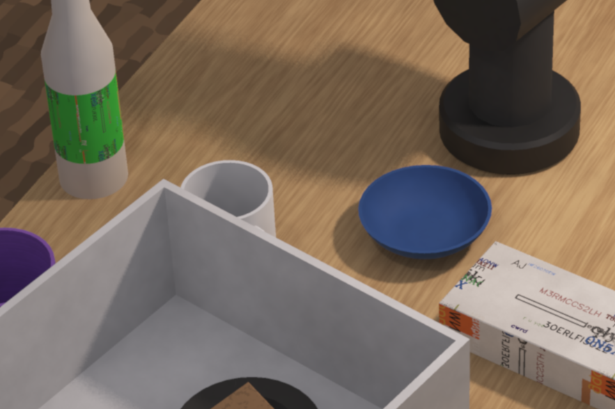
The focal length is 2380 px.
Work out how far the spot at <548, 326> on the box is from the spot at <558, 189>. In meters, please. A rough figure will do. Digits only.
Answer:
0.2
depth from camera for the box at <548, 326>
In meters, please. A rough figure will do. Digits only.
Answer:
1.8
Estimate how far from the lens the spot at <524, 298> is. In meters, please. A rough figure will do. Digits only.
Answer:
1.9
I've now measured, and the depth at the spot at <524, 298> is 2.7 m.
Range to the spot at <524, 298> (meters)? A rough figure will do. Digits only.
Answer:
2.7
